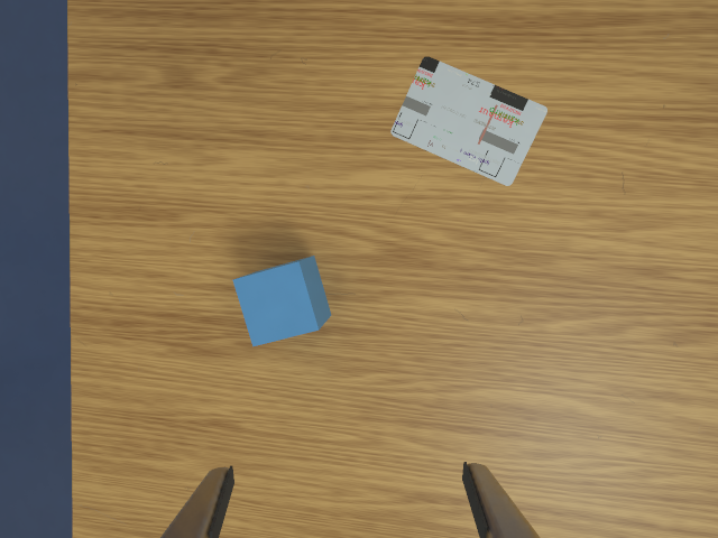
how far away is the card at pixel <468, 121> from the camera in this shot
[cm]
30.1cm

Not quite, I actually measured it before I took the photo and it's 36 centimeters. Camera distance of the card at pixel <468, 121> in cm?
36cm

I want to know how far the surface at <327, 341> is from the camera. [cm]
39.4cm

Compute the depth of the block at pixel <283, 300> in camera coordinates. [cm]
34.1cm

